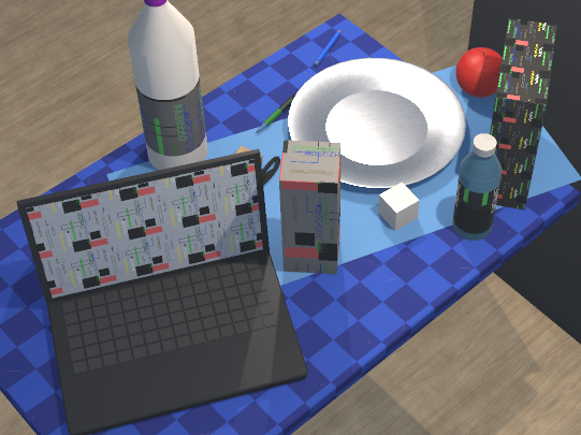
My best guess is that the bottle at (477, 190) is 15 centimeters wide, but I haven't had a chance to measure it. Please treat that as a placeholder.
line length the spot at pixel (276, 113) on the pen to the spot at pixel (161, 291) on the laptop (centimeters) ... 36
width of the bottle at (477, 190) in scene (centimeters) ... 5
